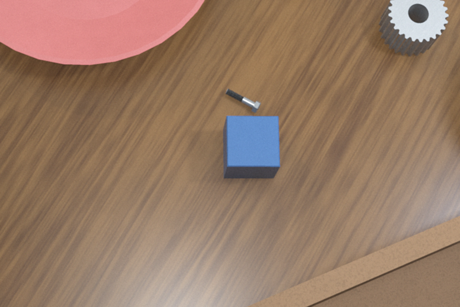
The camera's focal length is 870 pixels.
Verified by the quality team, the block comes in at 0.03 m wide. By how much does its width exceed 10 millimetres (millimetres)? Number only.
20
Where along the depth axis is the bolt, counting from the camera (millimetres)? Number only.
499
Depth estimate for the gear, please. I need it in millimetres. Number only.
499
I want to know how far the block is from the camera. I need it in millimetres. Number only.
468
